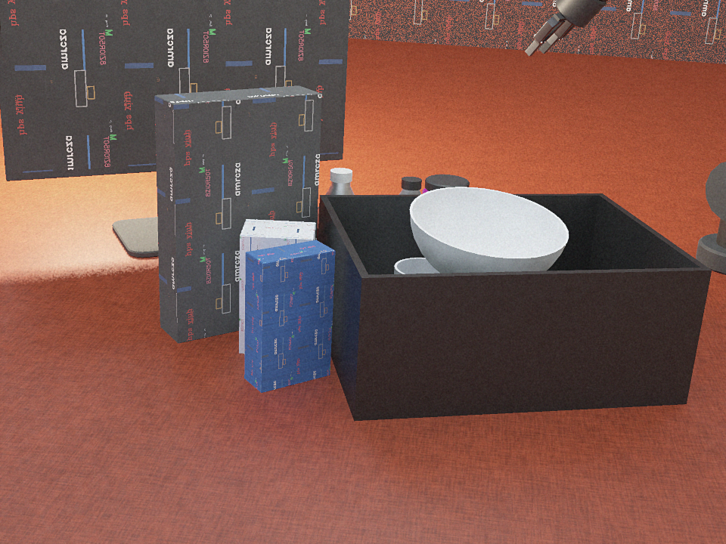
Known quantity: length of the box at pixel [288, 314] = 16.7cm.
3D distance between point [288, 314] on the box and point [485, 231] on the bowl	31.8cm
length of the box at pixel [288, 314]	16.7cm
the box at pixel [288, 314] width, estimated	10.3cm
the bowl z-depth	129.8cm
